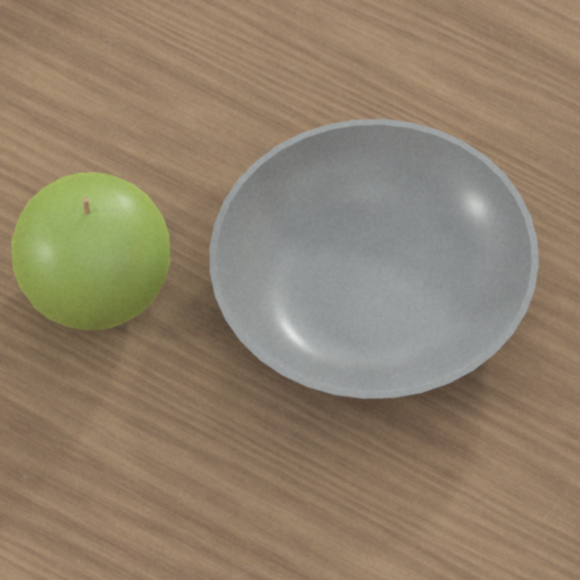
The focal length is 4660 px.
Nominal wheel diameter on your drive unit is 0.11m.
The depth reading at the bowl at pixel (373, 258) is 2.05m.
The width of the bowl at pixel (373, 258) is 0.14m.
